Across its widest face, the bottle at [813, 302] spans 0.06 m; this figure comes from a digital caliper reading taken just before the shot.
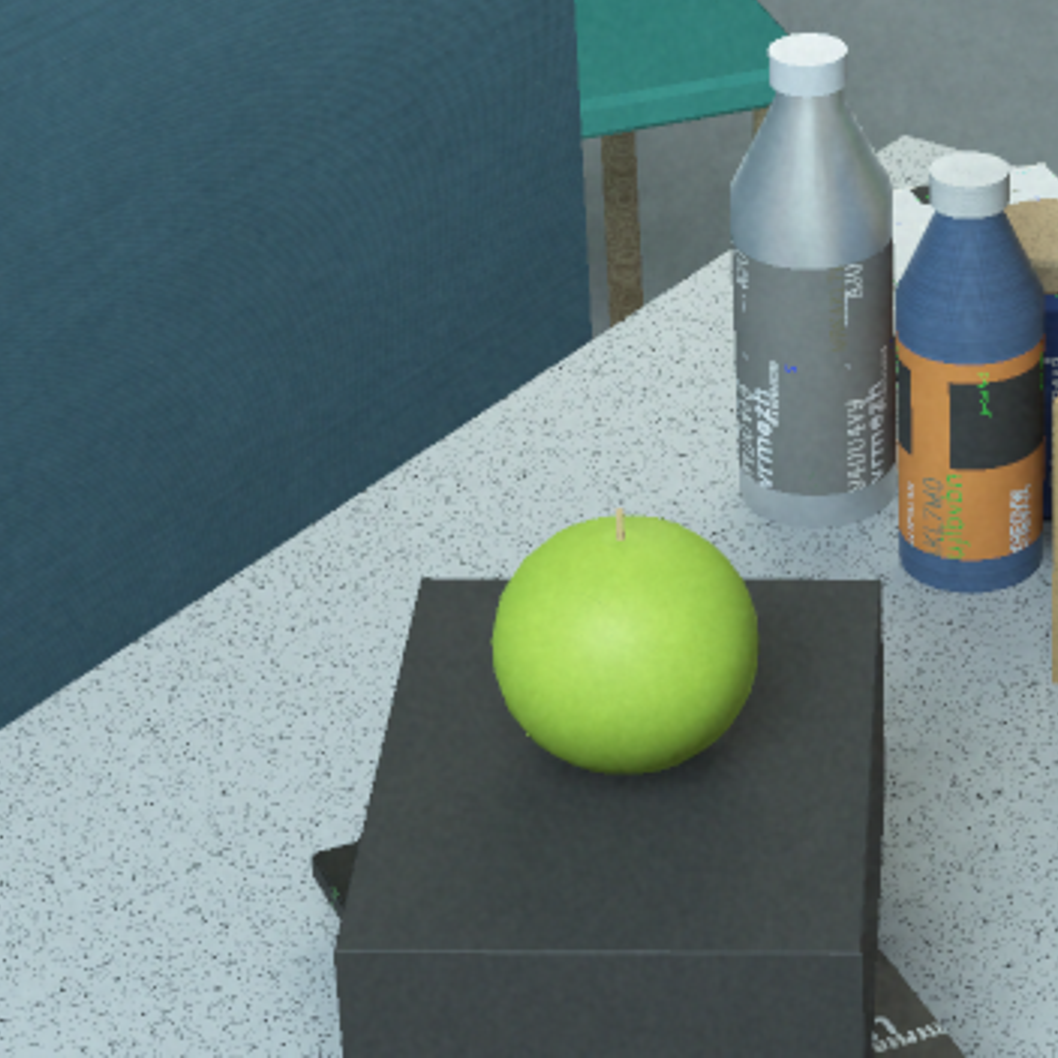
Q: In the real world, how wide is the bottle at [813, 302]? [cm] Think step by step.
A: Actual span = 6.0 cm, as given
So the width is 6.0 cm.
